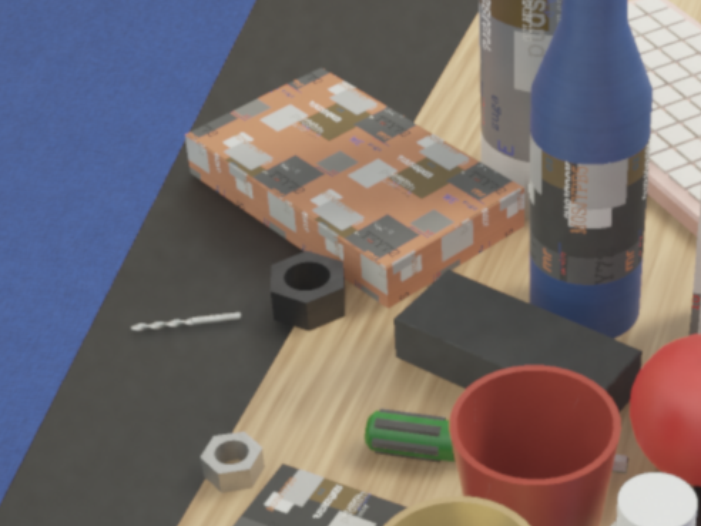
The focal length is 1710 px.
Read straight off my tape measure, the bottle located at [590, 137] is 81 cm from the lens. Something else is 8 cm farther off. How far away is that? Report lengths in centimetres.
That comes to 89 cm.
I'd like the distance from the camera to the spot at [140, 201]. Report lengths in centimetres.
237.2 cm from the camera.
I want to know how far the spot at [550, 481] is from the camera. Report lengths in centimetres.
That's 68.7 cm.
